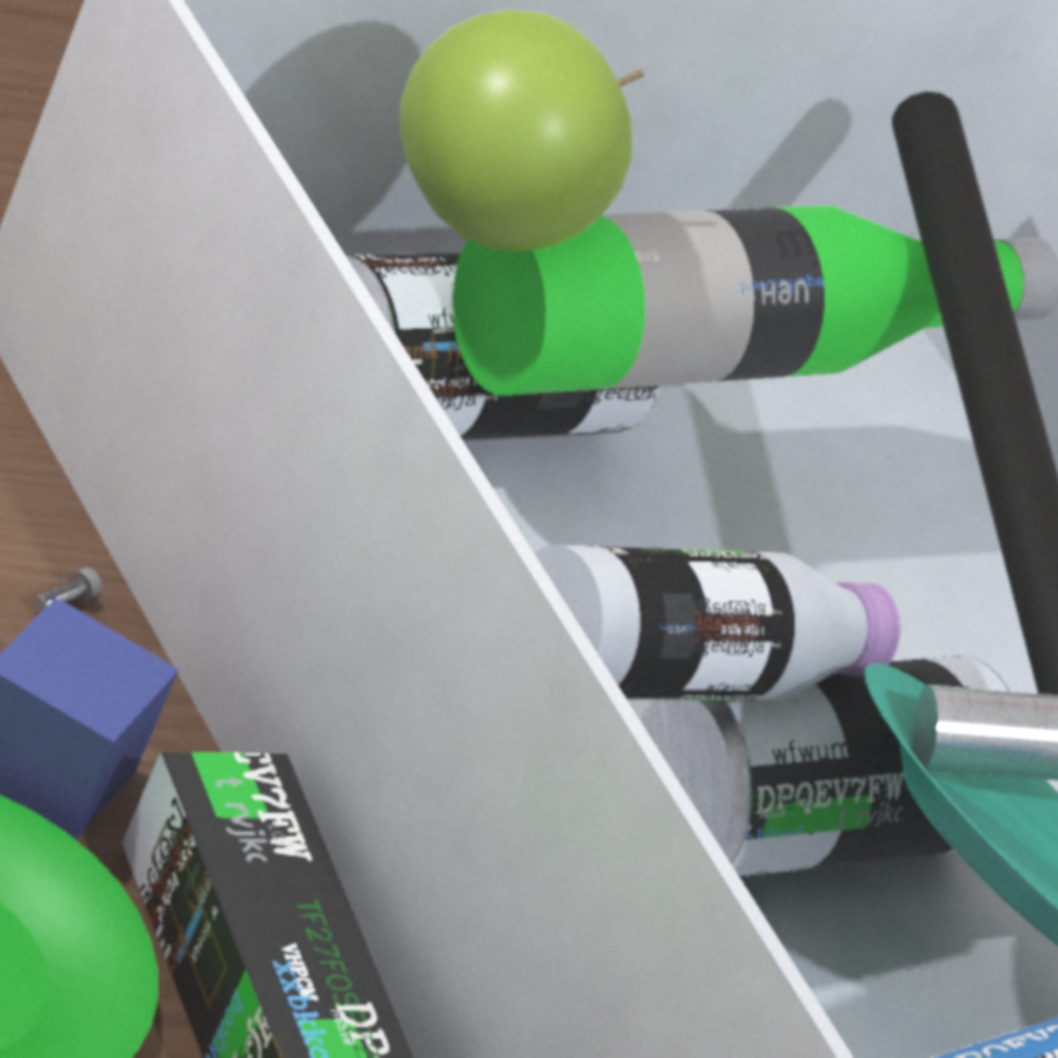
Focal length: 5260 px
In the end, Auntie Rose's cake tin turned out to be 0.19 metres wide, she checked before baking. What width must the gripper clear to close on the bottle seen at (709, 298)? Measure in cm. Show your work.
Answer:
Depth ≈ 181.5 cm
Endpoints: (690, 212), (701, 381)
Size in pixels = √((701 - 690)² + (381 - 212)²) = 169 px
Physical size = depth · size in pixels / focal length = 181.5 · 169 / 5260 = 5.8 cm
